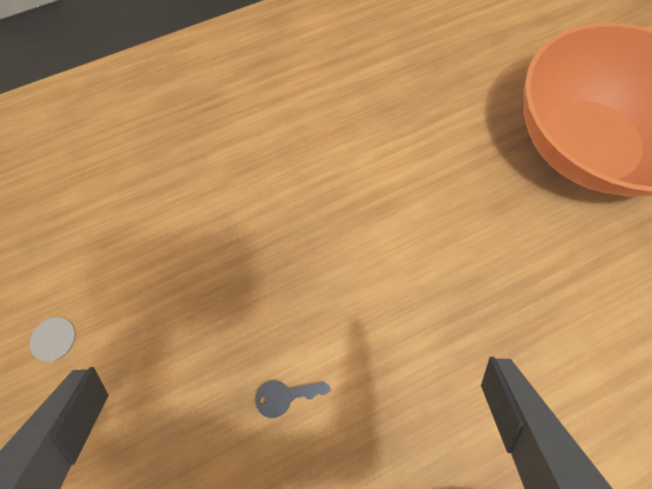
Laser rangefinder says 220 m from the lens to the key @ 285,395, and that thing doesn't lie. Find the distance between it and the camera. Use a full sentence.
Roughly 220 mm. The 220 m figure must have the wrong number or unit.

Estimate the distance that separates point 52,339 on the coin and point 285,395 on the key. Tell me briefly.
Looks like 141 mm.

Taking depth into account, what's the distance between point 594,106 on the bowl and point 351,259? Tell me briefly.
They're about 208 mm apart.

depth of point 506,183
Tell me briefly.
I'd say 268 mm.

